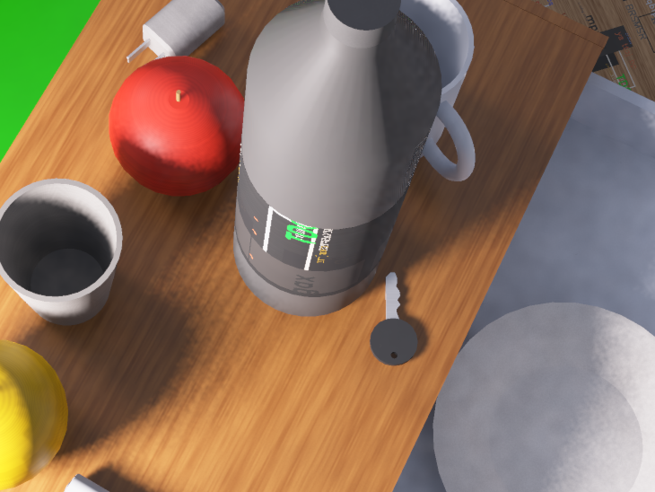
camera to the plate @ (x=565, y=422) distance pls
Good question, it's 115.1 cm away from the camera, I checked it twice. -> Depth: 115.1 cm.
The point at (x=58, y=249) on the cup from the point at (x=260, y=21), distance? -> It comes to 23.4 cm.
